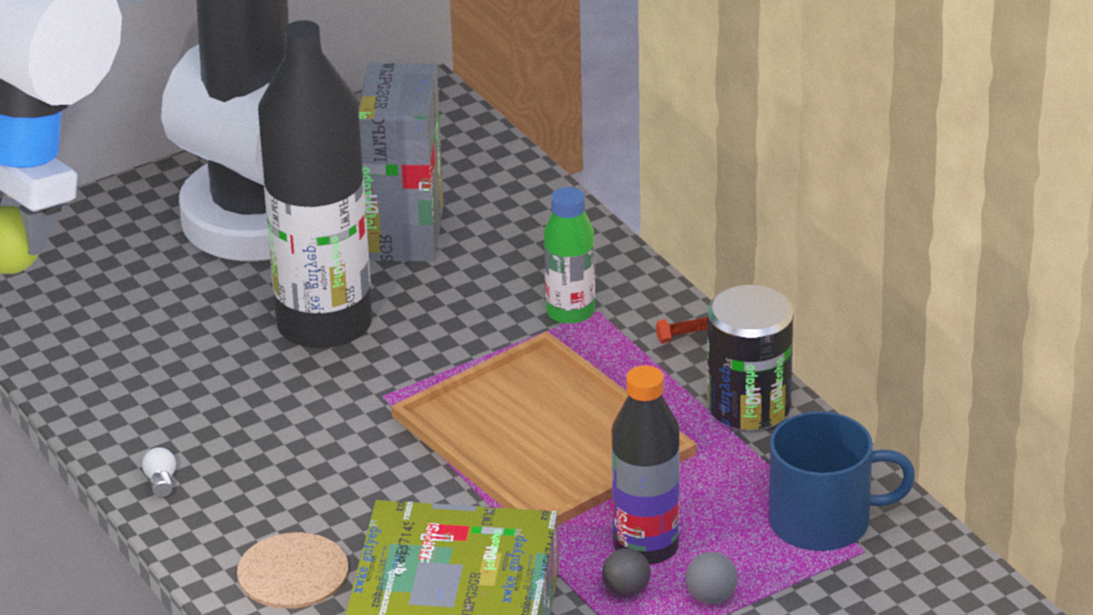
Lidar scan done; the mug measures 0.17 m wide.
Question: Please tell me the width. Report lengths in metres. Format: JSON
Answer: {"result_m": 0.17}

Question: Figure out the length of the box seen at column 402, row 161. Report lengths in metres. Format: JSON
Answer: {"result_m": 0.25}

